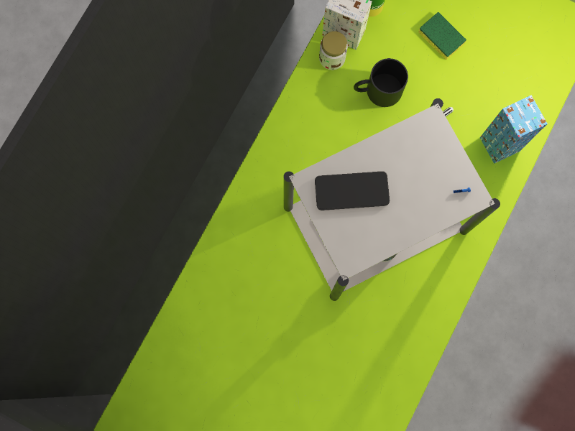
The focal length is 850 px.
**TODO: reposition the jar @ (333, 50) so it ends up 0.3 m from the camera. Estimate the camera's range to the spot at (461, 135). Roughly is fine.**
about 2 m

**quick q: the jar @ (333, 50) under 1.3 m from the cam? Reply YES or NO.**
NO

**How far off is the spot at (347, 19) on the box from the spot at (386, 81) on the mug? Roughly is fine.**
about 0.2 m

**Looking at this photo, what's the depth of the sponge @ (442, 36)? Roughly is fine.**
about 2 m

